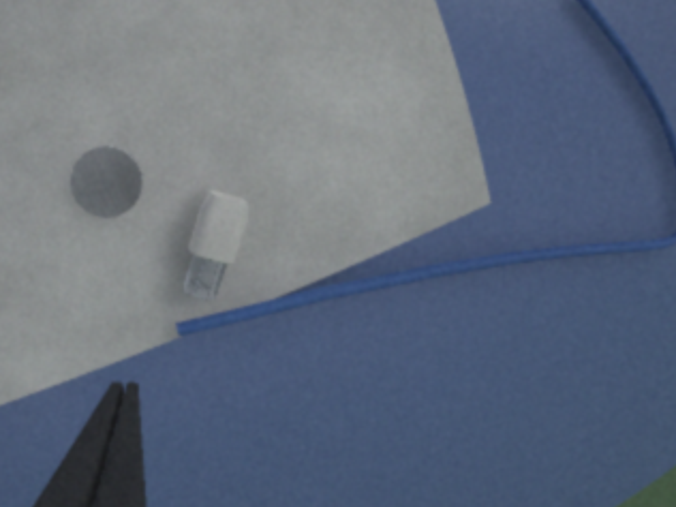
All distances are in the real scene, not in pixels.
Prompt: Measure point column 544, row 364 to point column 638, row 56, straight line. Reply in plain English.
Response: Measured in 3D, the distance from point column 544, row 364 to point column 638, row 56 is 0.164 metres.

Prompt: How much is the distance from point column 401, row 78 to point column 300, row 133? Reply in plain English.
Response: In the real scene, point column 401, row 78 and point column 300, row 133 are separated by 0.045 metres, point to point.

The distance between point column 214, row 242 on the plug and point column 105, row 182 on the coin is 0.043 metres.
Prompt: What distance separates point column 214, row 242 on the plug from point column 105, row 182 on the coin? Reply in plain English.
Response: As the crow flies, point column 214, row 242 on the plug to point column 105, row 182 on the coin is 0.043 metres.

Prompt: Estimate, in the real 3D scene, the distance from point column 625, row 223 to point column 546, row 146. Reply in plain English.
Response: Measured in 3D, the distance from point column 625, row 223 to point column 546, row 146 is 0.074 metres.

